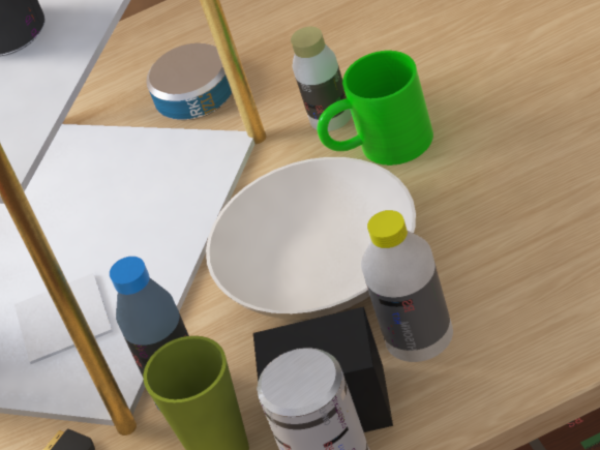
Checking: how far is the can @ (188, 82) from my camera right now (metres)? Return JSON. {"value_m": 1.78}
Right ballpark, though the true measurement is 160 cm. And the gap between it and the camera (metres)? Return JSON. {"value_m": 1.6}
